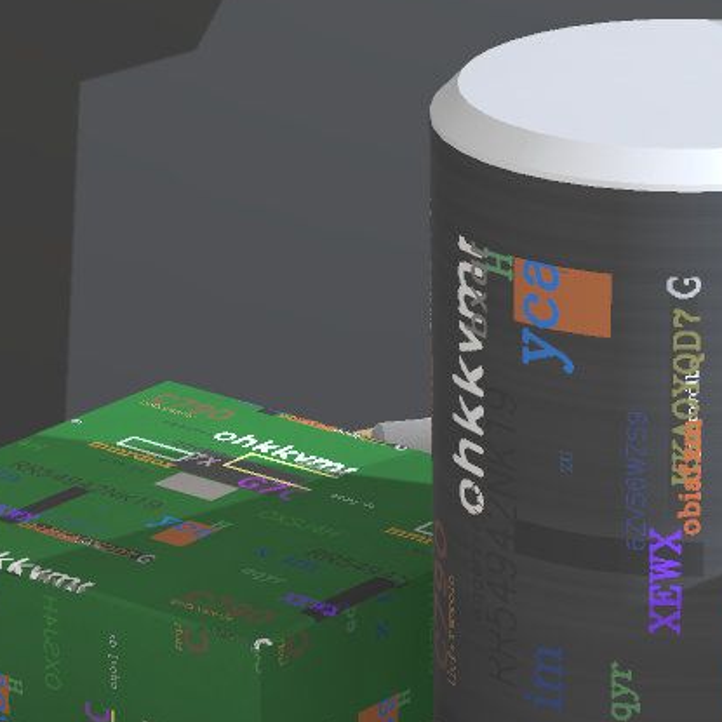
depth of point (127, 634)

around 0.805 meters

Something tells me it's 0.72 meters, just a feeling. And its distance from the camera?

around 0.805 meters

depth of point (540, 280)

around 0.75 meters

